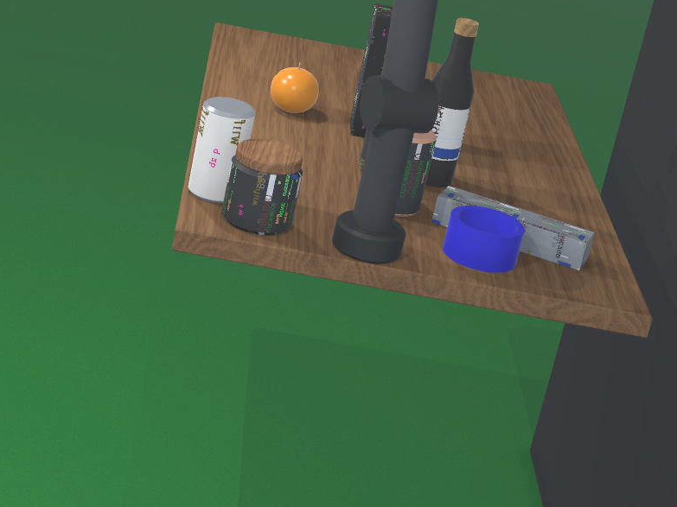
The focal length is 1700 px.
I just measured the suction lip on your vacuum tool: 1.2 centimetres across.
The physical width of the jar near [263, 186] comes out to 9 centimetres.
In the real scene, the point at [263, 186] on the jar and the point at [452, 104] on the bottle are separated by 37 centimetres, point to point.
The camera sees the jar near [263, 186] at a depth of 205 centimetres.
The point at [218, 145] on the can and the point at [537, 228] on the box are 42 centimetres apart.
